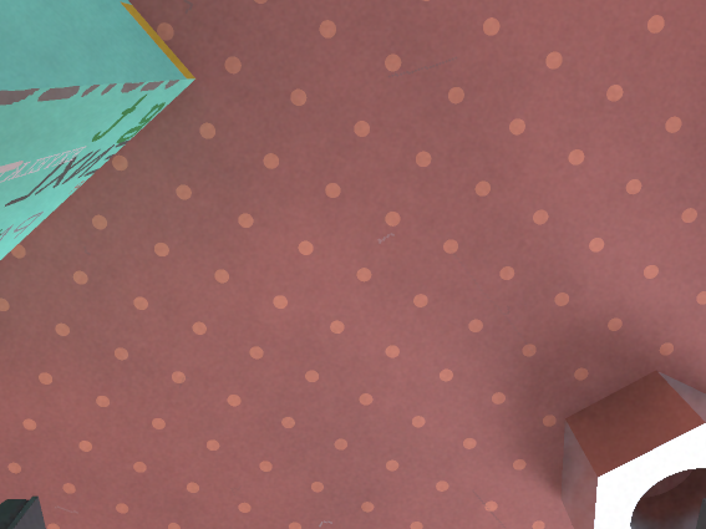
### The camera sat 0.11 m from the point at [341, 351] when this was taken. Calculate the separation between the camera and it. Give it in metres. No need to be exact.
0.11

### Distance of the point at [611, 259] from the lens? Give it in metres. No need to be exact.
0.1

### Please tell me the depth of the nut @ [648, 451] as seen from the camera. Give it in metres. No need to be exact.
0.09

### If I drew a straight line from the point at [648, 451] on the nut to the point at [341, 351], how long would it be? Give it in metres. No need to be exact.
0.05

